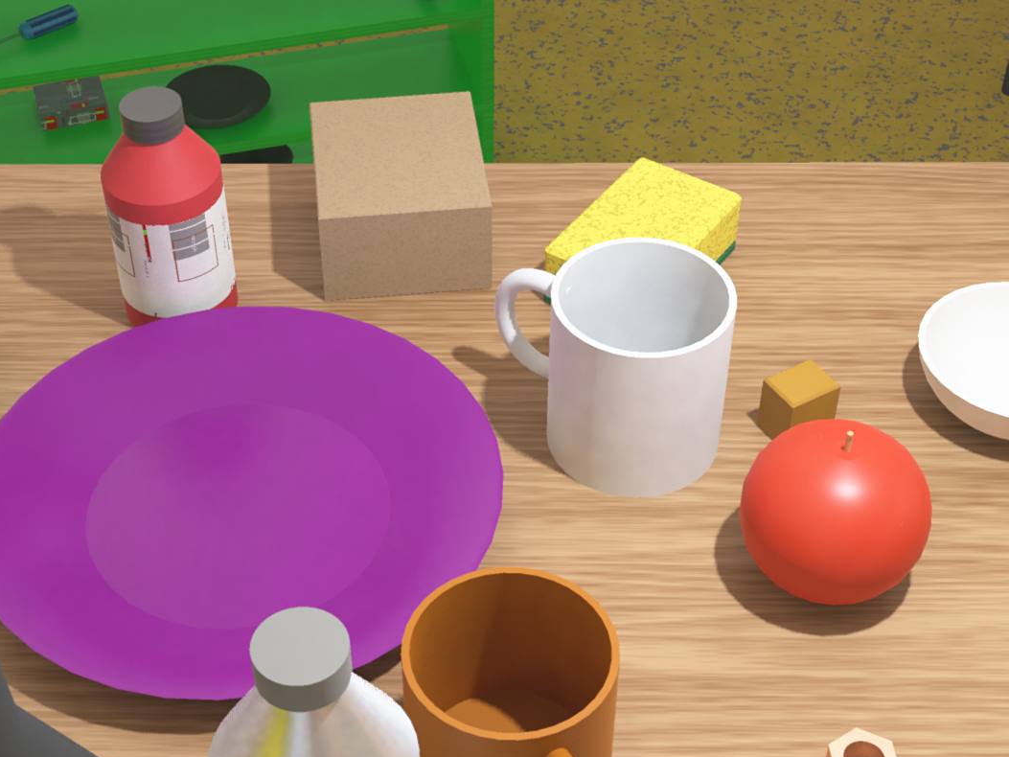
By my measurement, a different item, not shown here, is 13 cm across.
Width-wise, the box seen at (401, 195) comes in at 9 cm.
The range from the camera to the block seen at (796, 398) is 83 cm.
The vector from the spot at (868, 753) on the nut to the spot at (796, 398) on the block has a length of 18 cm.
